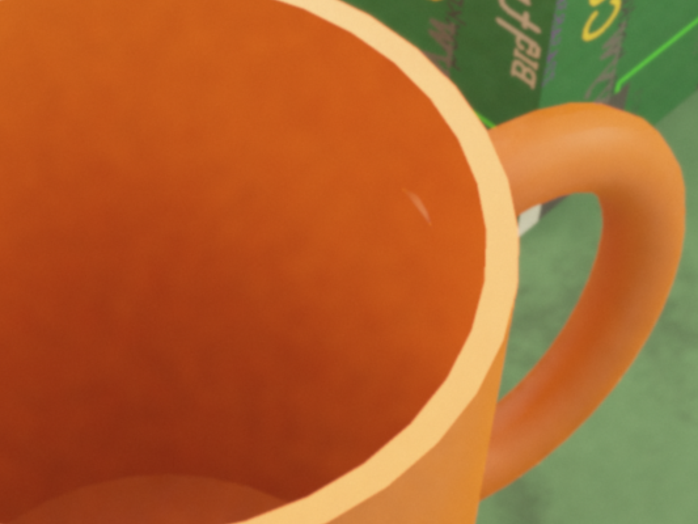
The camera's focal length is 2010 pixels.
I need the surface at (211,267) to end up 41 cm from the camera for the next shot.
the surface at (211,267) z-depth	25.3 cm
